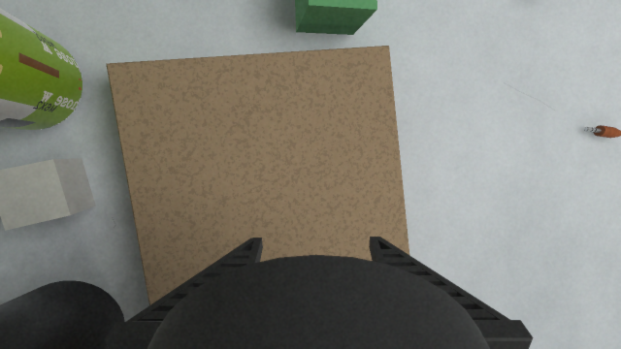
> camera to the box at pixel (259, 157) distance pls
18.6 cm or so.
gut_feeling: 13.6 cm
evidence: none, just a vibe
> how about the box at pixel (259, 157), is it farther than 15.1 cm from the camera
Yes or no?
yes
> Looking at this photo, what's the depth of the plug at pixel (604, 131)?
Depth: 25.8 cm.
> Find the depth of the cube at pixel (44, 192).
15.9 cm from the camera.
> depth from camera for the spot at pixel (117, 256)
Roughly 19.5 cm from the viewpoint.
